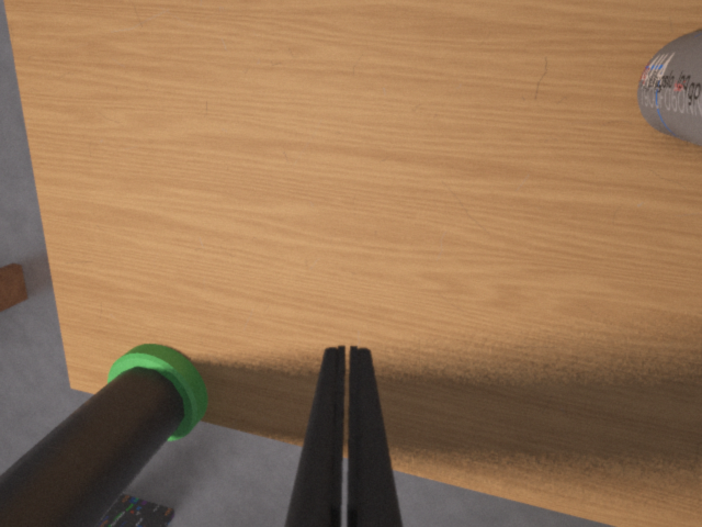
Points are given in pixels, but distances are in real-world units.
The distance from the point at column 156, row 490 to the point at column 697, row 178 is 2108 mm.
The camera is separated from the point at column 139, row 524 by 1849 mm.
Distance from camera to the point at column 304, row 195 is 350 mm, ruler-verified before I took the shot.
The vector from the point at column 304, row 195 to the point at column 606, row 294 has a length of 212 mm.
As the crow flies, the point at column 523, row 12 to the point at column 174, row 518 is 2196 mm.
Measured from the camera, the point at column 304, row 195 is 350 mm away.
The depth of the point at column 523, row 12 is 277 mm.
